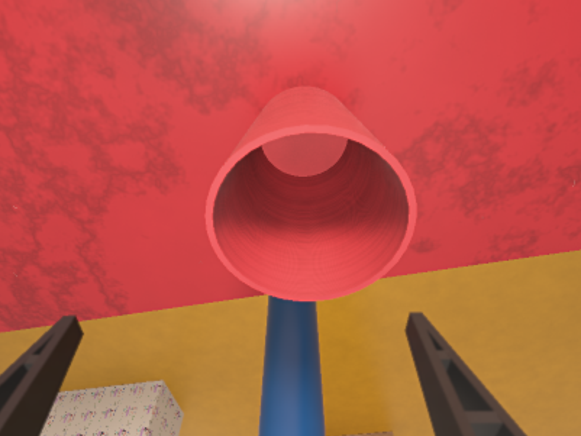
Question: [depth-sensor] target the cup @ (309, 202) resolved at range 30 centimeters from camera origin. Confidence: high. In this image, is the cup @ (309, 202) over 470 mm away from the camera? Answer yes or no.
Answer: No.

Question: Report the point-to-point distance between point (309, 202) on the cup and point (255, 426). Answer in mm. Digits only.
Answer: 2271

